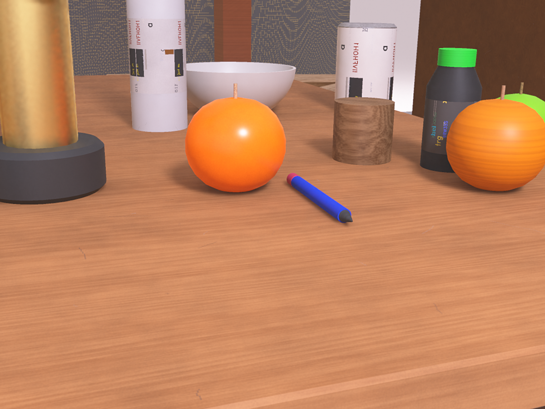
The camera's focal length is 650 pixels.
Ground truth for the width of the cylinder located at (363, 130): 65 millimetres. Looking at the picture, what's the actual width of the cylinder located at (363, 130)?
65 millimetres
